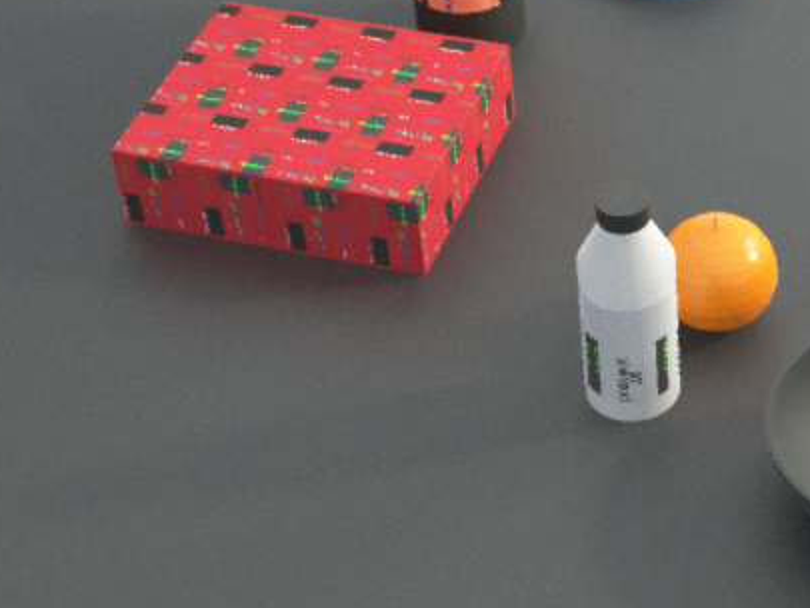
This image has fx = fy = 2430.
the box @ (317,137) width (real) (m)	0.22
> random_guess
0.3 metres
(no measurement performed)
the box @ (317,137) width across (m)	0.22
